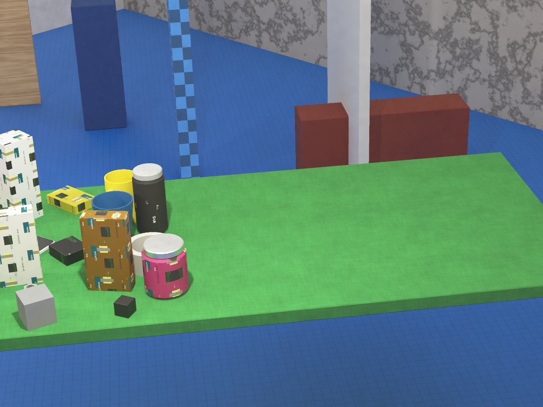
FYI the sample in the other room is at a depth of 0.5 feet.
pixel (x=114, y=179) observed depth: 7.9 feet
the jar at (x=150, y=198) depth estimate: 7.5 feet
